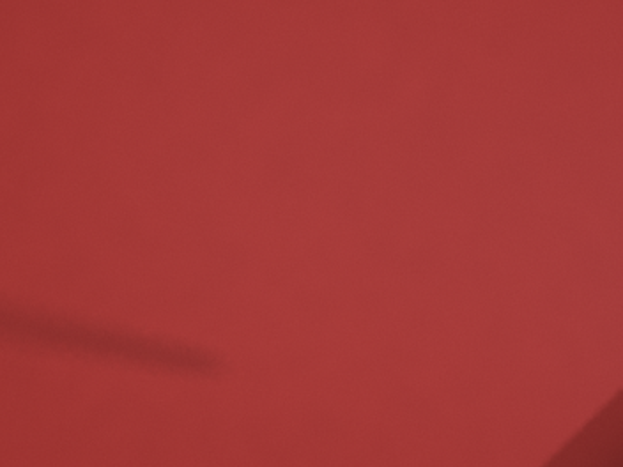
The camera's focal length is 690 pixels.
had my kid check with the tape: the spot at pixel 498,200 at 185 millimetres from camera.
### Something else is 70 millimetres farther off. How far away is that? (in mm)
255

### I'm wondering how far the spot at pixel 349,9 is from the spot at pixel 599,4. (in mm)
61

